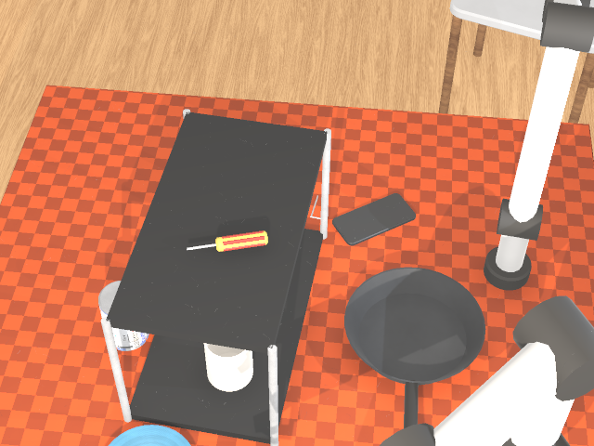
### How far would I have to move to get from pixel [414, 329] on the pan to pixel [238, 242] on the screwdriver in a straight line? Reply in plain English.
Around 42 centimetres.

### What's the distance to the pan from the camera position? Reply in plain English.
It's 180 centimetres away.

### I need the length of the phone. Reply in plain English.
15 centimetres.

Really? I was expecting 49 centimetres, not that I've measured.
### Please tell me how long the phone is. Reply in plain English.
That's around 15 centimetres.

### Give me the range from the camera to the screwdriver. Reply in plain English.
It's 155 centimetres away.

